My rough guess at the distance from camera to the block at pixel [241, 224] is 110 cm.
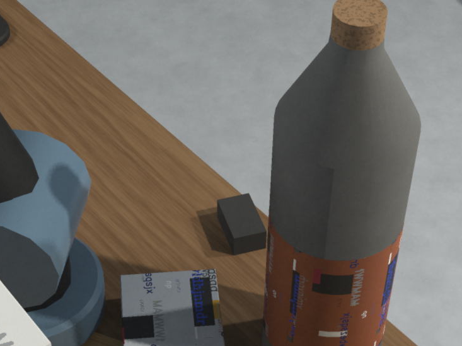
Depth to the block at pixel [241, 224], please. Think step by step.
True size ~ 3.2 cm
Opposite edges: (223, 231), (259, 216)
Apparent size = sqrt((259 - 223)**2 + (231 - 216)**2) = 39 px
Focal length ~ 1120 px
Distance = focal length * true size / apparent size = 1120 * 3.2 / 39 = 91.9 cm
